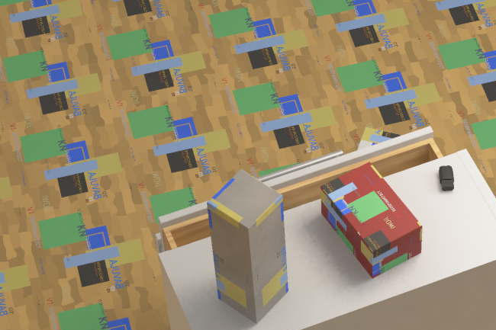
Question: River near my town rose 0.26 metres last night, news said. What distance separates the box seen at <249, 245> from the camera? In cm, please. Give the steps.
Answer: Physical size ~ 9.4 cm
Edges: (212, 248), (285, 244)
Apparent size = sqrt((285 - 212)**2 + (248 - 244)**2) = 73 px
Focal length ~ 1720 px
Distance from the camera = focal length * physical size / apparent size = 1720 * 9.4 / 73 = 221.5 cm
